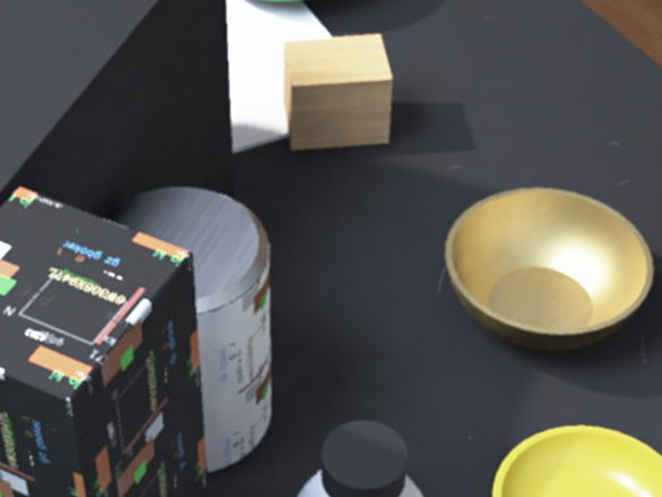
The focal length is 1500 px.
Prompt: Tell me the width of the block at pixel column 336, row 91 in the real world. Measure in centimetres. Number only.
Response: 5.6

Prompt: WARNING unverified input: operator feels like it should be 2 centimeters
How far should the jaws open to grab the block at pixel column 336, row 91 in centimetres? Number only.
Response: 5.6

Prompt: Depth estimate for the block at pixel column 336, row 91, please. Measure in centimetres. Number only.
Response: 78.4

